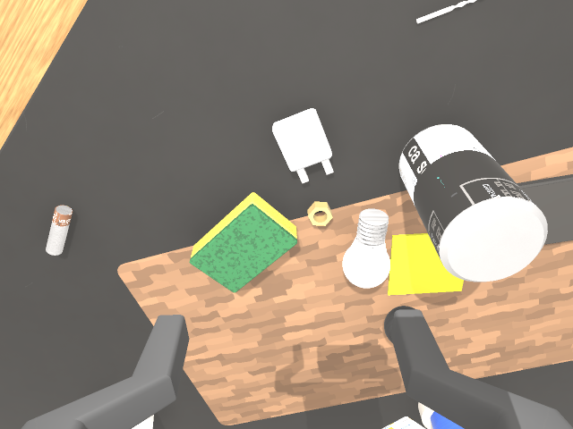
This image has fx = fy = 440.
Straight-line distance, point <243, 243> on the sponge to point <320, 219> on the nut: 0.07 m.
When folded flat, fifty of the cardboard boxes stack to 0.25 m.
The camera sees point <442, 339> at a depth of 0.5 m.
